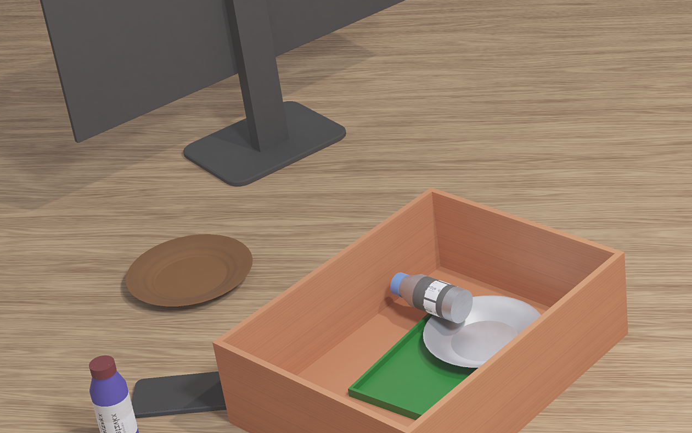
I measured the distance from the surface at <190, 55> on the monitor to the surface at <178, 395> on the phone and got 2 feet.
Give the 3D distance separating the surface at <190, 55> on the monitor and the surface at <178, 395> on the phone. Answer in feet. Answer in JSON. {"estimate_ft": 2}
